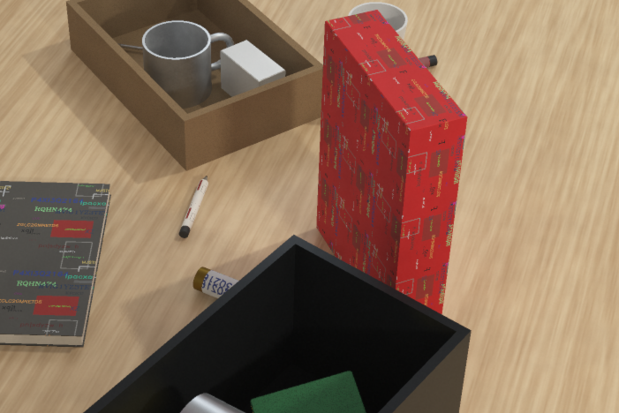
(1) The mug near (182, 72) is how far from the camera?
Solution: 171 cm
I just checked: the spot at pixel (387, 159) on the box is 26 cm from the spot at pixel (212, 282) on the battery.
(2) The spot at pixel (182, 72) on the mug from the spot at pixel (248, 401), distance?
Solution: 49 cm
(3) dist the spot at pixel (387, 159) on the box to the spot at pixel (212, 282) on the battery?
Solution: 26 cm
